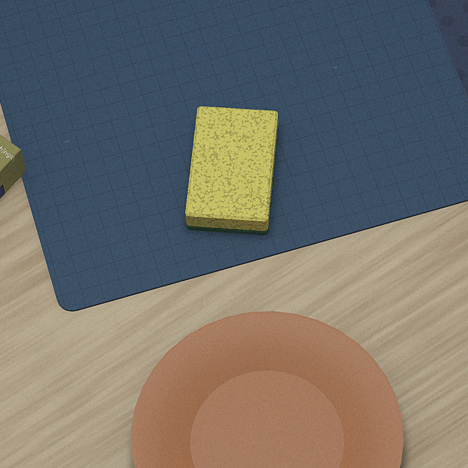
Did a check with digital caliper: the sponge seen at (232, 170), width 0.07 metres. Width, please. 0.07 metres
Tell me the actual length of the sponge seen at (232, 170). approximately 0.11 metres
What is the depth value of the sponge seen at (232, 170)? approximately 1.78 metres
